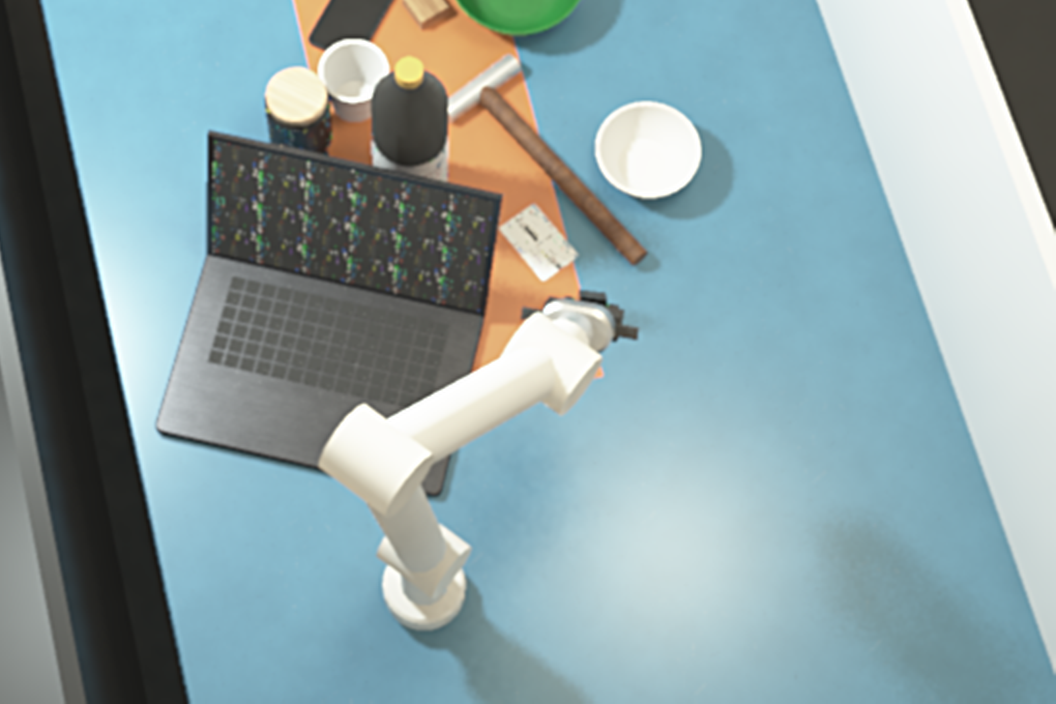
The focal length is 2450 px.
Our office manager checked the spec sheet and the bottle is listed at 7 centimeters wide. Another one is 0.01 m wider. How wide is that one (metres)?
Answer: That would be 0.08 m.
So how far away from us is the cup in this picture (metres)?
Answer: The camera is 2.51 m from the cup.
